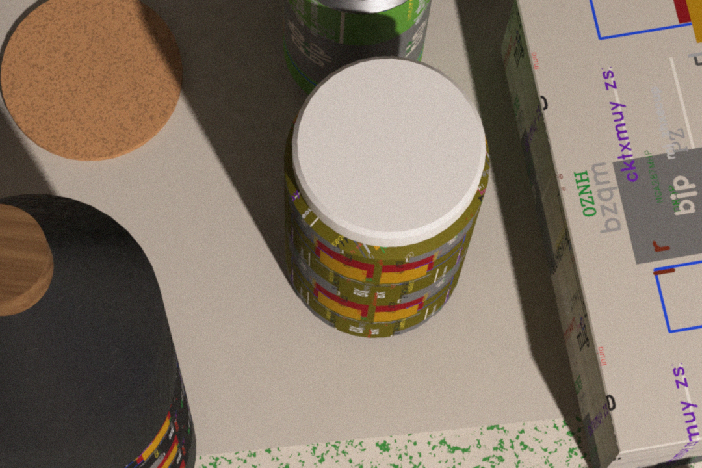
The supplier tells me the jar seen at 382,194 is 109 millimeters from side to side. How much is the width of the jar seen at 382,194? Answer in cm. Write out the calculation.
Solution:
True size = 10.9 cm (as stated)
There's nothing to calculate: the width is 10.9 cm.
